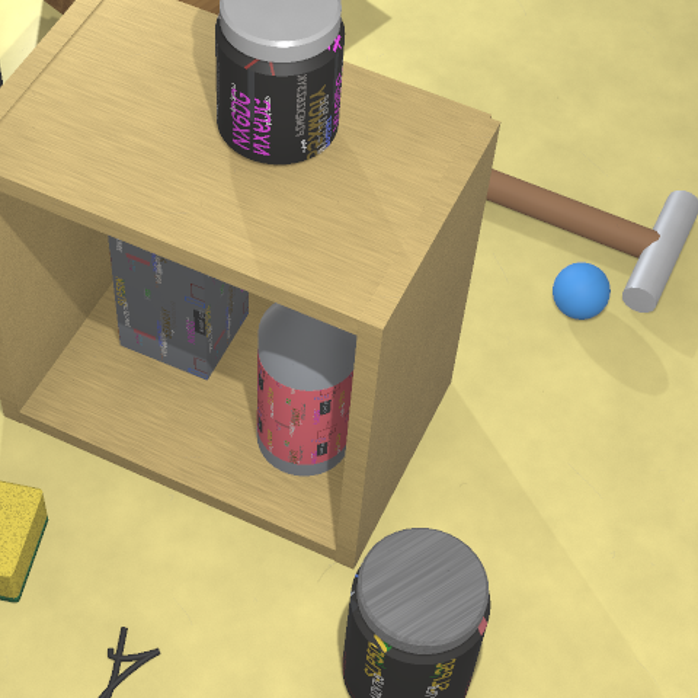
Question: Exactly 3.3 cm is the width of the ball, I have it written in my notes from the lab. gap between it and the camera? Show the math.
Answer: Physical size ≈ 3.3 cm, as given
Opposite edges: (561, 311), (601, 271)
Apparent size = √((601 - 561)² + (311 - 271)²) = 57 px
Focal length ≈ 1540 px
Distance from the camera = focal length · physical size / apparent size = 1540 · 3.3 / 57 = 89.2 cm
